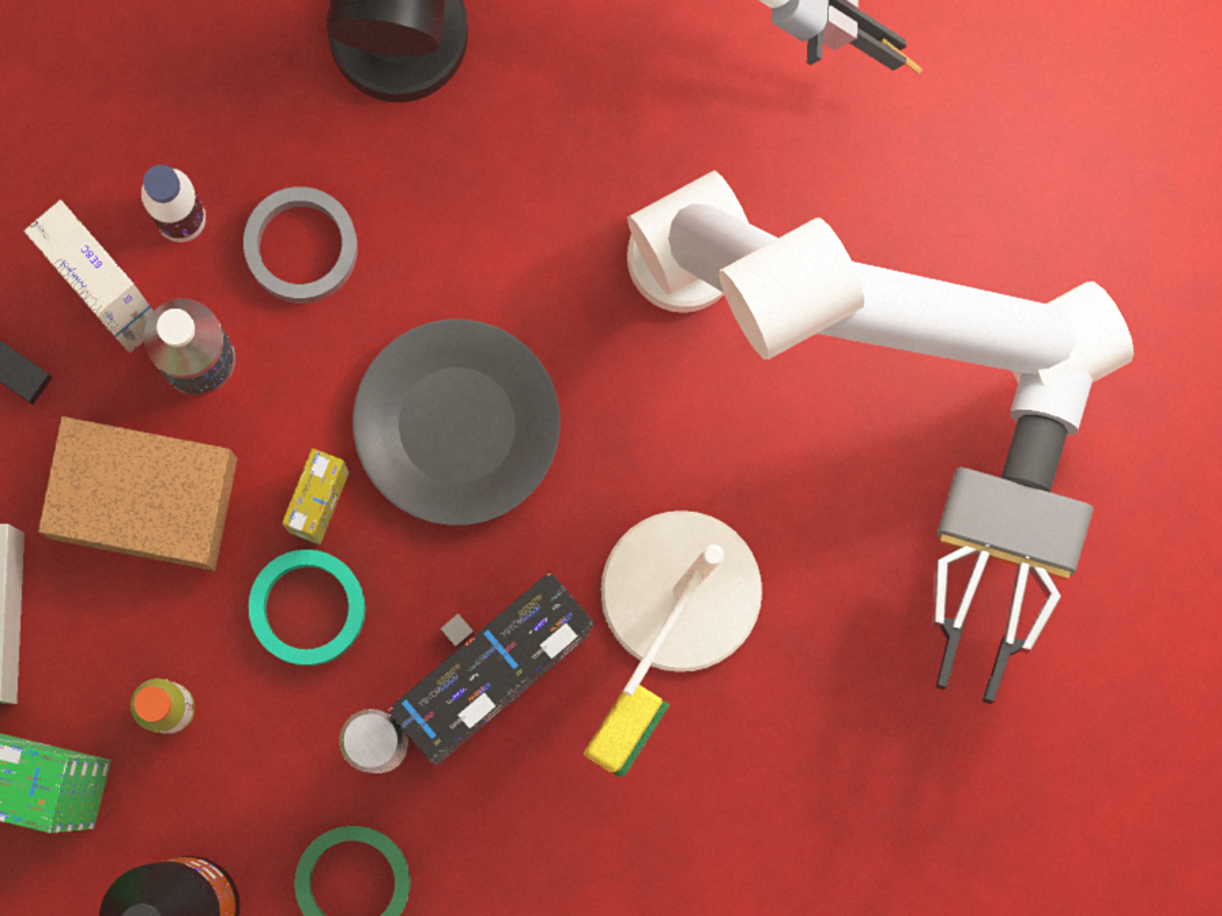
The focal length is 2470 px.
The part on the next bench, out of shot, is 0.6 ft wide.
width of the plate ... 0.6 ft.
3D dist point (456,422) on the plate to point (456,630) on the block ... 0.6 ft.
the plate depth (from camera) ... 7.3 ft.
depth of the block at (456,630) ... 7.2 ft.
